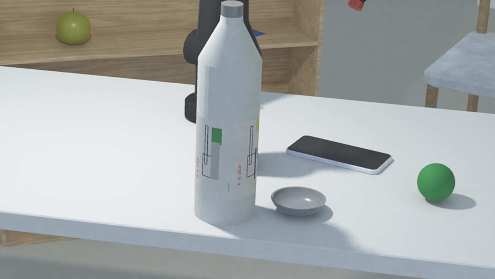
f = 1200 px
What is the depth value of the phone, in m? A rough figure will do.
1.9 m

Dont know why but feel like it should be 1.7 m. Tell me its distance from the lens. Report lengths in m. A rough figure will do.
1.9 m

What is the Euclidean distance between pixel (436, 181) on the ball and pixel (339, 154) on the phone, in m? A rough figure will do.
0.2 m

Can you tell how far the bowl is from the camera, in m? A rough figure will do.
1.8 m

